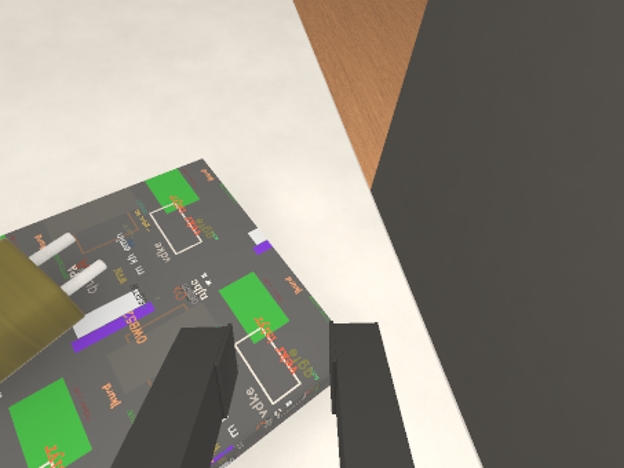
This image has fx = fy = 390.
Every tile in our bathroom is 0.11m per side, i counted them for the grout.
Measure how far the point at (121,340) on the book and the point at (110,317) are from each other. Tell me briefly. About 0.011m, straight-line.
